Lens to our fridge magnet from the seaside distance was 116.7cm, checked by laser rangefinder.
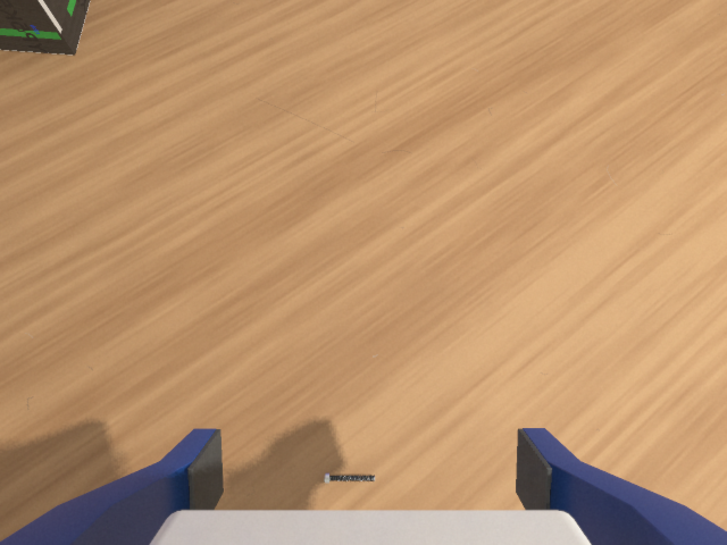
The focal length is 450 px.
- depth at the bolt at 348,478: 20.4cm.
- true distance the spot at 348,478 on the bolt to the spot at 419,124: 19.8cm.
